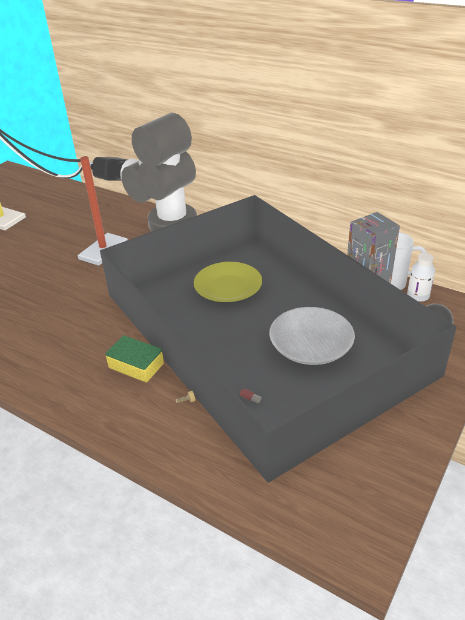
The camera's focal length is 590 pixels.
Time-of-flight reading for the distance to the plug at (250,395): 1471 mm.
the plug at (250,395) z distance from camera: 1471 mm.
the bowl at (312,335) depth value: 1653 mm.
